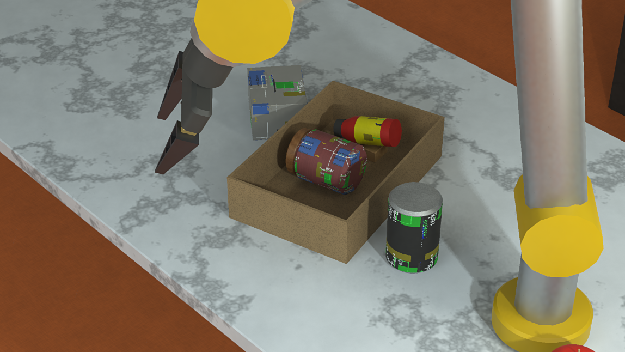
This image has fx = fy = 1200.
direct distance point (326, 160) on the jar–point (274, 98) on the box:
0.19 m
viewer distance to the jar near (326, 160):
1.77 m
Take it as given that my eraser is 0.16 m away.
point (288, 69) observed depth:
1.97 m
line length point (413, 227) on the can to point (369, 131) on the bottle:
0.26 m
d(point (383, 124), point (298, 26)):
0.45 m
